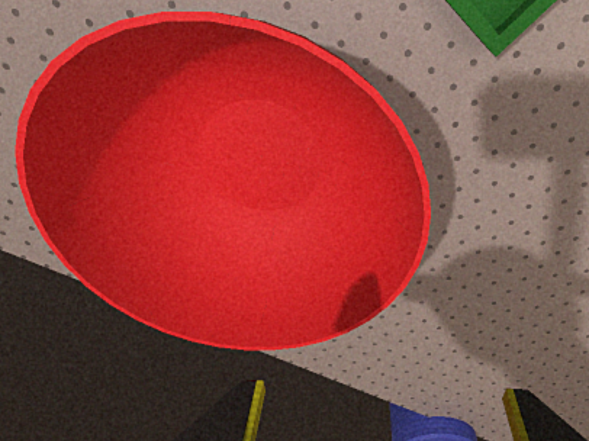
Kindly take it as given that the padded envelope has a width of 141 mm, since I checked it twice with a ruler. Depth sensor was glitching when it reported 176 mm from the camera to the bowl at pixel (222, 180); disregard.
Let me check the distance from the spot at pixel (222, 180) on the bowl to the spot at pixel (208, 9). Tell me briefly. About 96 mm apart.
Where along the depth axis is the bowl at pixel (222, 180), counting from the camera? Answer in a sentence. It's roughly 260 mm from the lens.
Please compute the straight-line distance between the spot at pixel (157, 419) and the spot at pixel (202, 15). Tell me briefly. 2441 mm or so.
